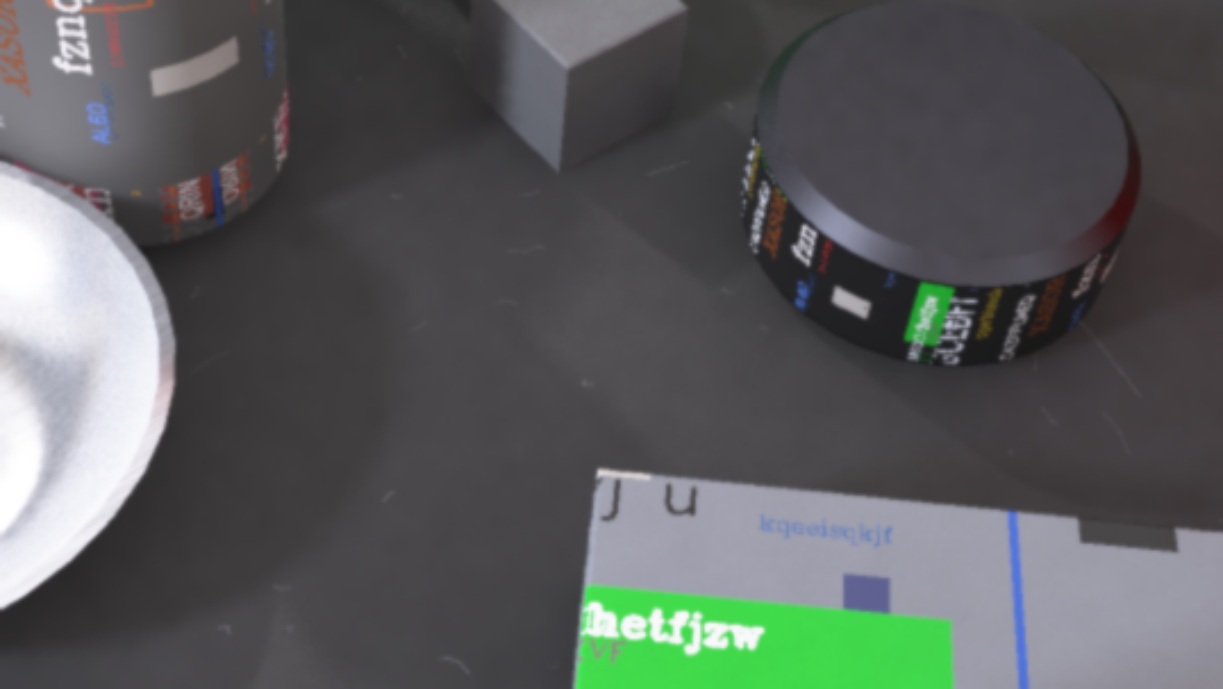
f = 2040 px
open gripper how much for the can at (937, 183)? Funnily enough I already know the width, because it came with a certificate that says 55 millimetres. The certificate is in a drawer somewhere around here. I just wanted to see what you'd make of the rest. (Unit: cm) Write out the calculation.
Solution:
Actual span = 5.5 cm (as stated)
So the width is 5.5 cm.
